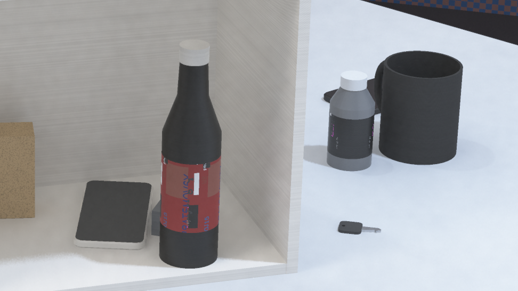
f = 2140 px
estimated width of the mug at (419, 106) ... 0.09 m
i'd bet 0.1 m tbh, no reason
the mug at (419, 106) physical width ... 0.09 m
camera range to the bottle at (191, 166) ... 2.12 m
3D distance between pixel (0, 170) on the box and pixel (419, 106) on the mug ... 0.5 m
